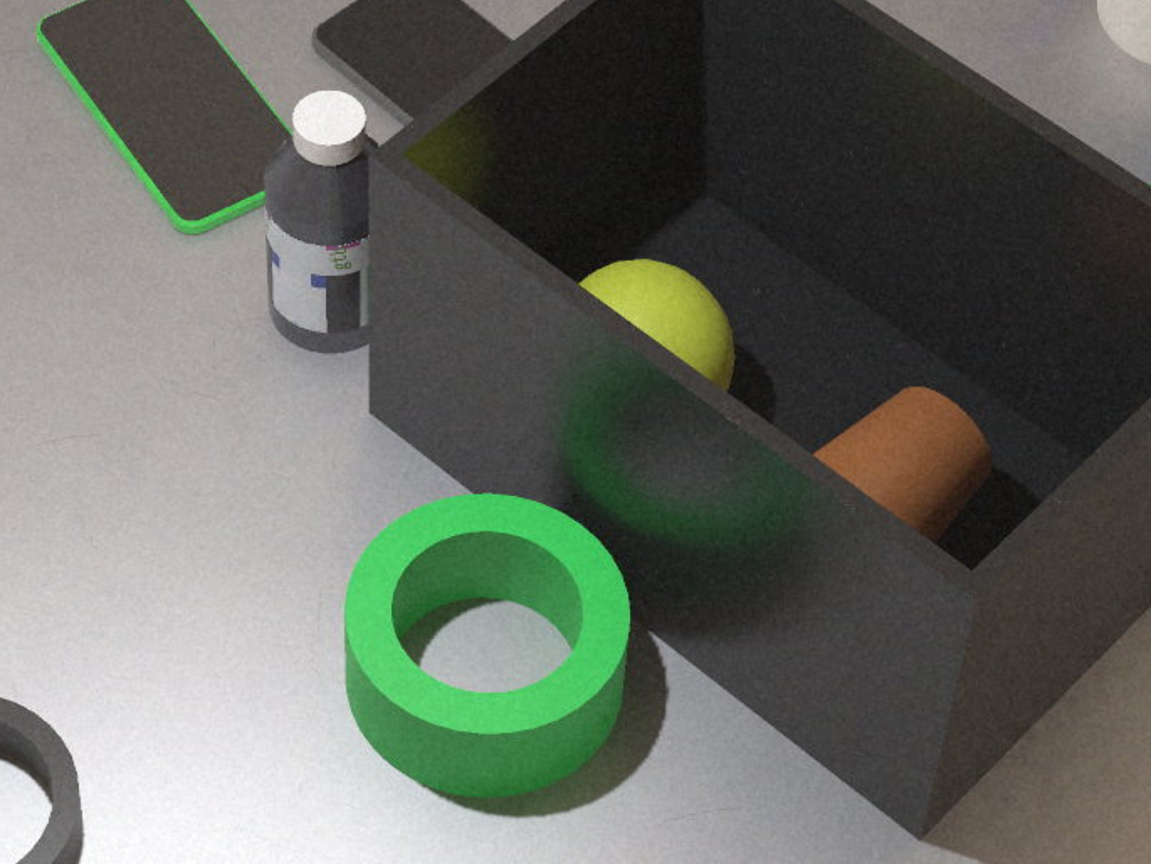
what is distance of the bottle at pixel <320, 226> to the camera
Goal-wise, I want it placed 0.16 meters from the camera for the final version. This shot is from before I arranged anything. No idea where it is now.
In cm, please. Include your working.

True span ~ 4.3 cm
Edge pixels: (266, 218), (367, 224)
Span in the image = sqrt((367 - 266)**2 + (224 - 218)**2) = 101 px
Focal length ~ 3610 px
Depth = focal length * true span / span in the image = 3610 * 4.3 / 101 = 153.7 cm
